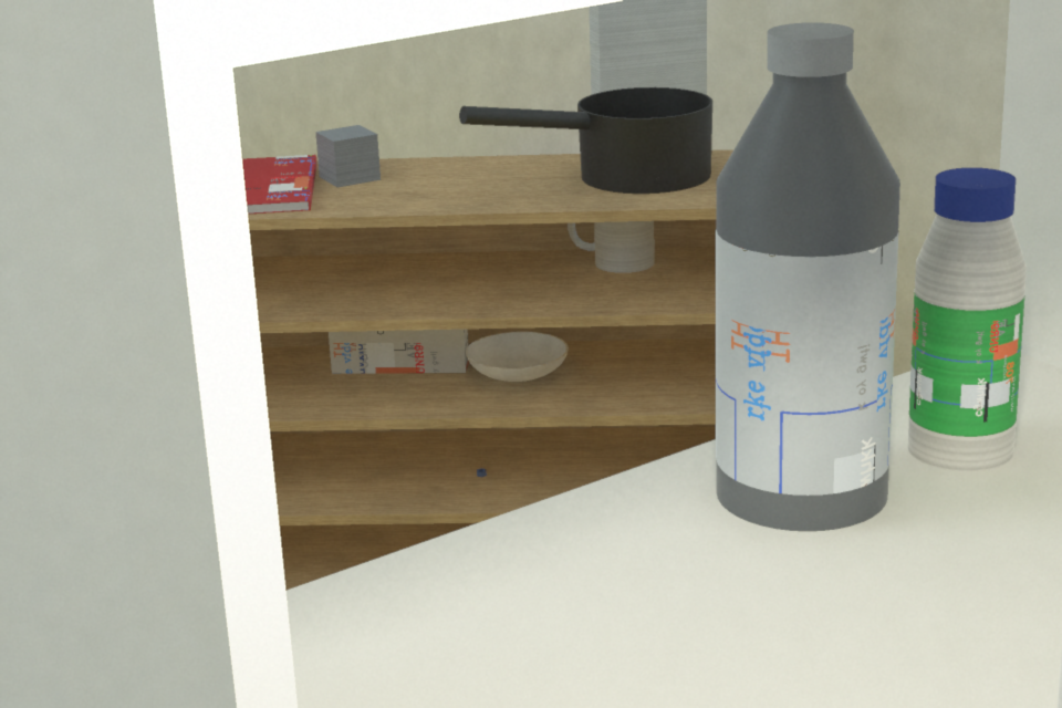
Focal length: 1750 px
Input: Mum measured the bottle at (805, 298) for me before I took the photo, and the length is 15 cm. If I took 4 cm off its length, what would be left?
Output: That would be 11 cm.
